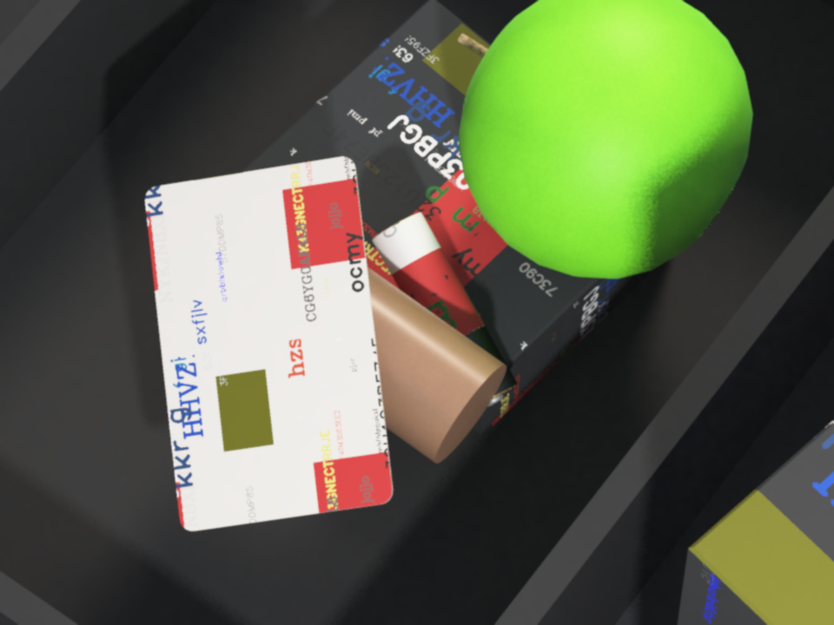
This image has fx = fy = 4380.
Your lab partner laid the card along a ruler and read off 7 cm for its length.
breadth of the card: 4.4 cm
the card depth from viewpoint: 87.5 cm
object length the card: 7 cm
